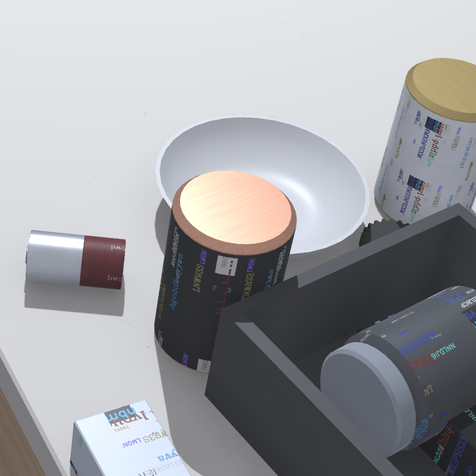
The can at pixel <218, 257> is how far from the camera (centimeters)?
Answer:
It's roughly 71.3 cm from the lens.
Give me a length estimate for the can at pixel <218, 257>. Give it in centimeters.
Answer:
It's 12.6 cm long.
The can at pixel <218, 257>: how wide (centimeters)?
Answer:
Approximately 6.7 cm.
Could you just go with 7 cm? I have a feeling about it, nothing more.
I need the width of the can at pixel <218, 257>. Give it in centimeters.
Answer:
Probably around 6.7 cm.
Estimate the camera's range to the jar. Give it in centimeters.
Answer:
Somewhere near 71.4 cm.
